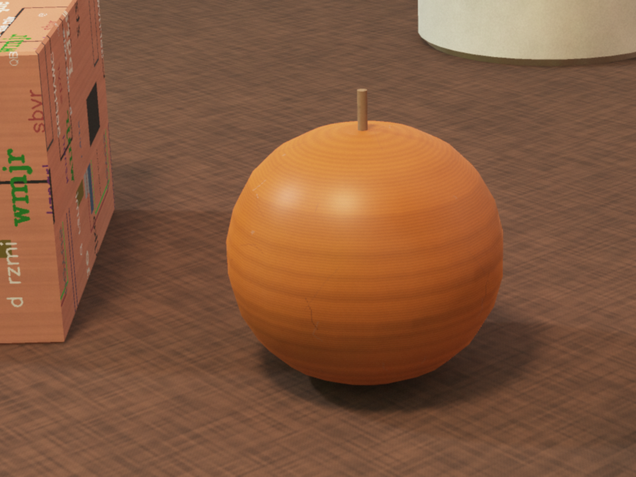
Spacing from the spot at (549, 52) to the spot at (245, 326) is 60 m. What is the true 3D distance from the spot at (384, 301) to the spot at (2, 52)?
around 0.122 m
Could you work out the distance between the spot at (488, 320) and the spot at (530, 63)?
around 0.292 m
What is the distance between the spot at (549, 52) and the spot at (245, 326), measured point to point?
That 60 m doesn't fit this picture. I'd estimate 0.31 m.
